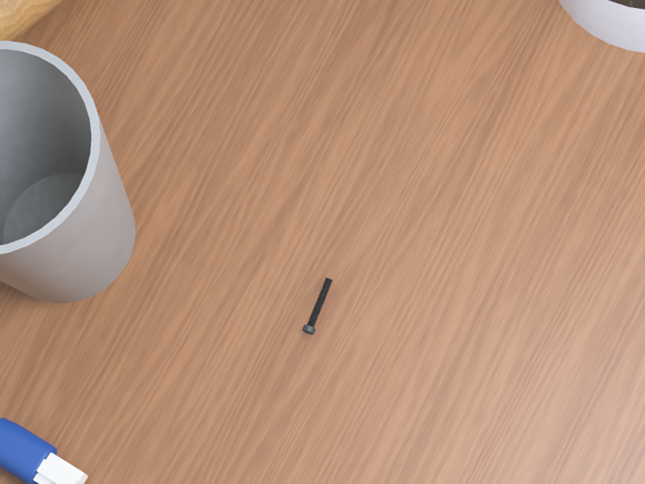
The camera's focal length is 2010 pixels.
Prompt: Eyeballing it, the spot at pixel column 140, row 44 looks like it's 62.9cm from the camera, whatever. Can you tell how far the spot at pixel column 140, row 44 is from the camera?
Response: Around 78.1cm.

